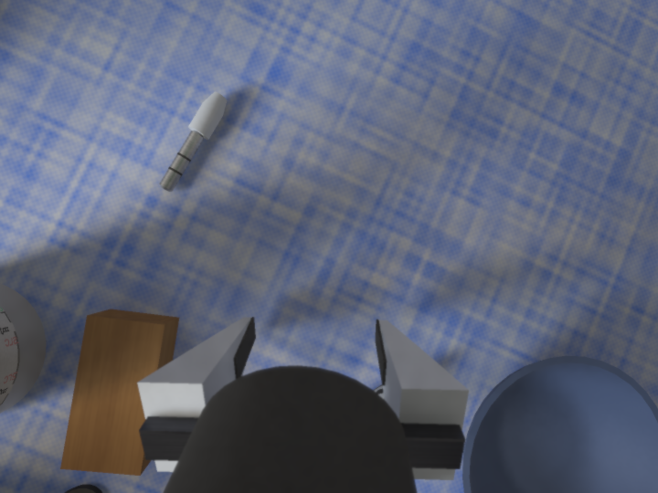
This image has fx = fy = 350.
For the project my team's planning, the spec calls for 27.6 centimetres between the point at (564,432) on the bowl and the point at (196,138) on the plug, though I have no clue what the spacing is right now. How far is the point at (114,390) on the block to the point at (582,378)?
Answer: Approx. 20.7 centimetres
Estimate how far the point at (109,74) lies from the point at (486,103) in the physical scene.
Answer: Approx. 18.4 centimetres
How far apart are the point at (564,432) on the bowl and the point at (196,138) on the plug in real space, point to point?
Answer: Approx. 22.6 centimetres
